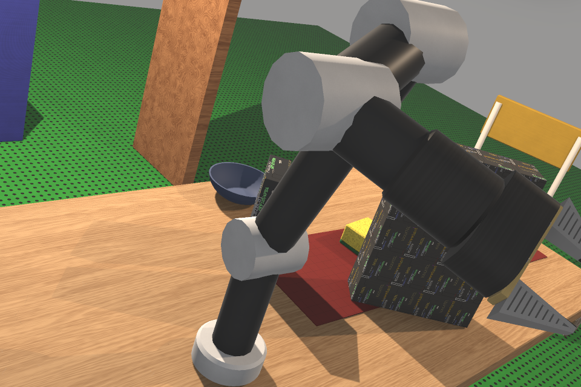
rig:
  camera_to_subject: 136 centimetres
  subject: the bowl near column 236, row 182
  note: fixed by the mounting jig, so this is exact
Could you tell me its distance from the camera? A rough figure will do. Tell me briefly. The bowl near column 236, row 182 sits 136 centimetres from the camera.
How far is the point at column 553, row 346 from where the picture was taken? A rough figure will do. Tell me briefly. The range from the camera to the point at column 553, row 346 is 304 centimetres.
